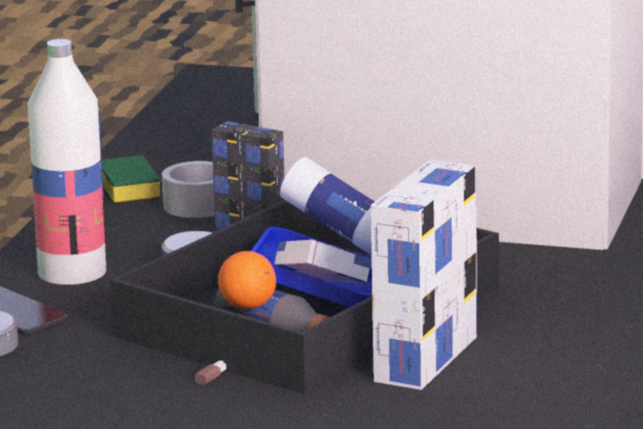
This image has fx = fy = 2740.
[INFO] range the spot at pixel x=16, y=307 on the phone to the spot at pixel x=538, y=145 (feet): 2.3
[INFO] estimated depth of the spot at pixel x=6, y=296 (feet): 11.4
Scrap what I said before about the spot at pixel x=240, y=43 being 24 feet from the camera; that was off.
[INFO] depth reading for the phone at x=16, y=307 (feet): 11.3
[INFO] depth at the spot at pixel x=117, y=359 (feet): 10.8
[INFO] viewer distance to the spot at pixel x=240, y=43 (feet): 24.1
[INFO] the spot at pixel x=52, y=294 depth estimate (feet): 11.5
